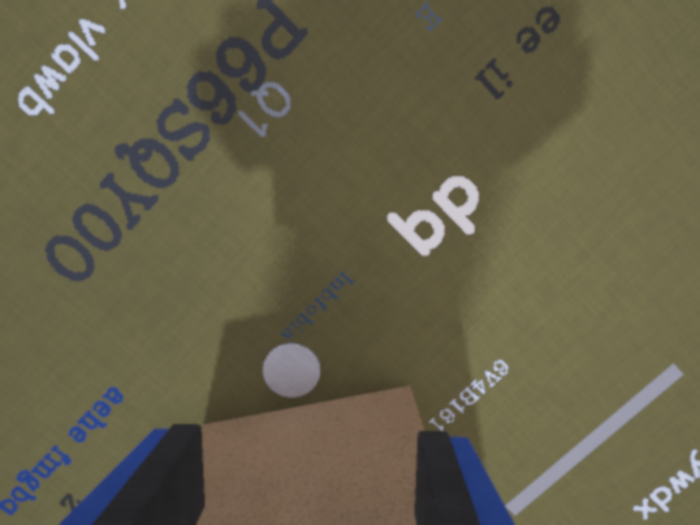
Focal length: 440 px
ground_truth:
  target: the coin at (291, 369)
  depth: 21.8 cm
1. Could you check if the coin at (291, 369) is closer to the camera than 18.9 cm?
no
